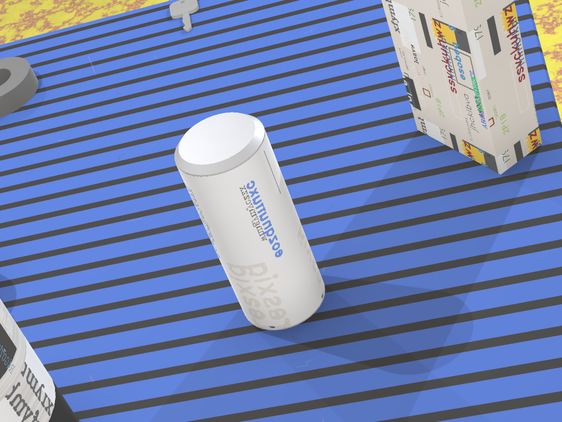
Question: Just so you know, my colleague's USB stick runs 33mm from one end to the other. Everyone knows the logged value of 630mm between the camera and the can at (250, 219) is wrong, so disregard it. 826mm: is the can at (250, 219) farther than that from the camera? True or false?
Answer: false

